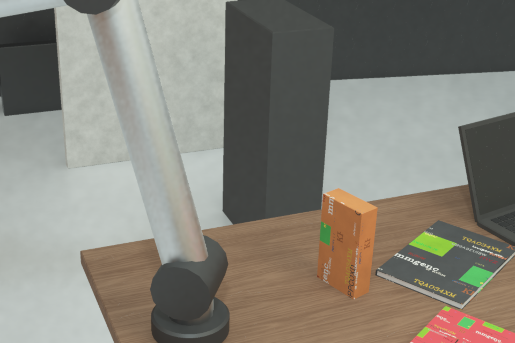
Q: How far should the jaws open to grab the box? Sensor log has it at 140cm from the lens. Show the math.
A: Depth ~ 140.0 cm, as given
Opposite edges: (319, 241), (373, 246)
Span in pixels = sqrt((373 - 319)**2 + (246 - 241)**2) = 54 px
Focal length ~ 830 px
Real span = depth * span in pixels / focal length = 140.0 * 54 / 830 = 9.1 cm
